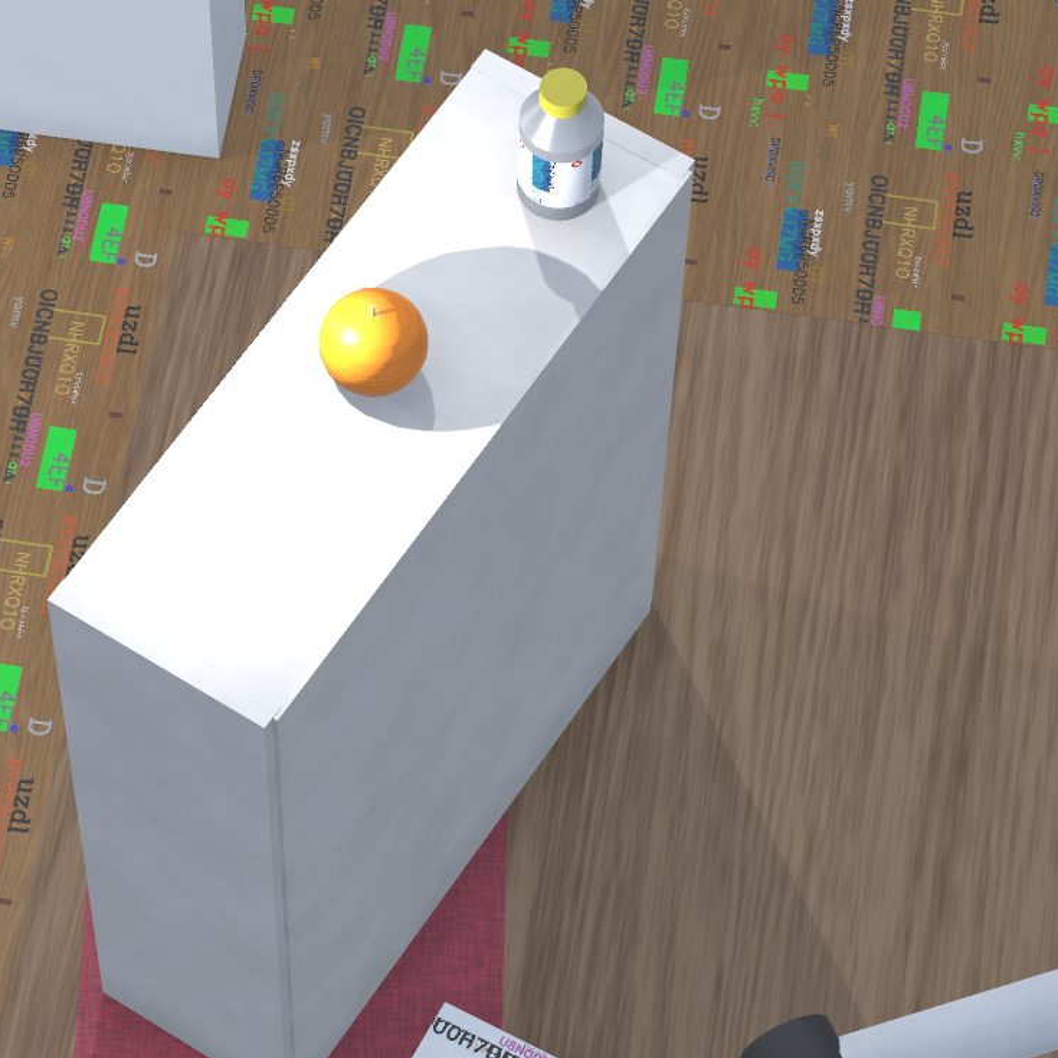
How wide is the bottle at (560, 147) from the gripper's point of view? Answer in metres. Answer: 0.05 m
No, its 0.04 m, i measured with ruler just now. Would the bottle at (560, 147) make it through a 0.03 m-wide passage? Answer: no
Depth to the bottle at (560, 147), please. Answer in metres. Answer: 2.17 m
